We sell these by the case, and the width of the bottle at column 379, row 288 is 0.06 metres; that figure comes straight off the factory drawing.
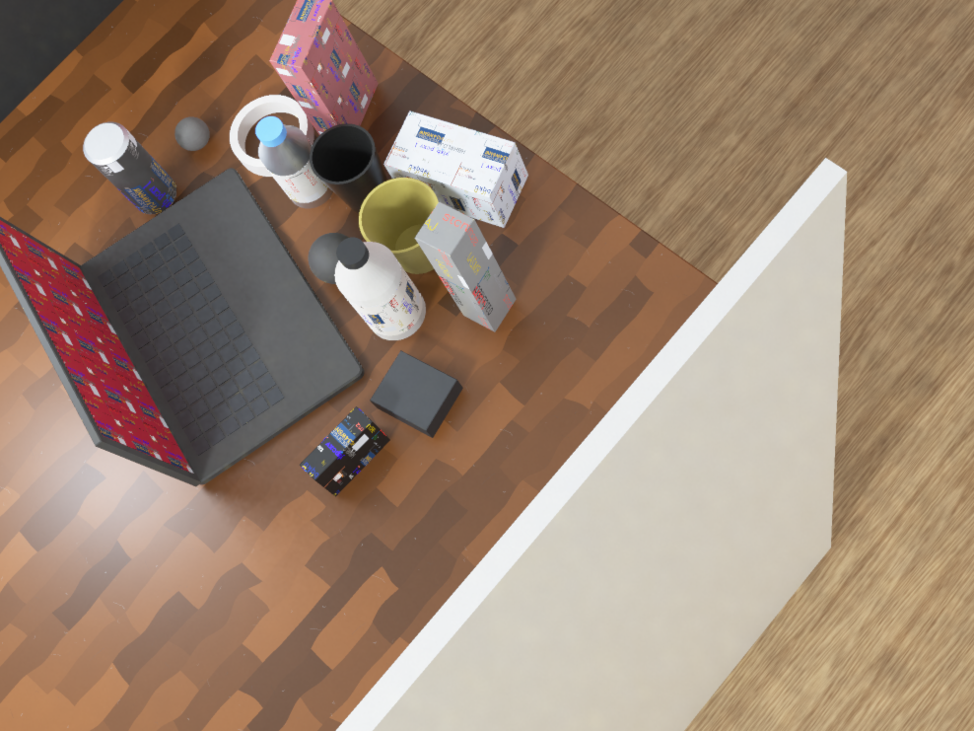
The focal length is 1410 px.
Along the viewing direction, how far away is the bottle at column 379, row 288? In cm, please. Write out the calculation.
Actual span = 6.0 cm (from the question)
Endpoints: (353, 305), (402, 268)
Apparent span = √((402 - 353)² + (305 - 268)²) = 61 px
Depth = focal length × actual span / apparent span = 1410 × 6.0 / 61 = 138.7 cm
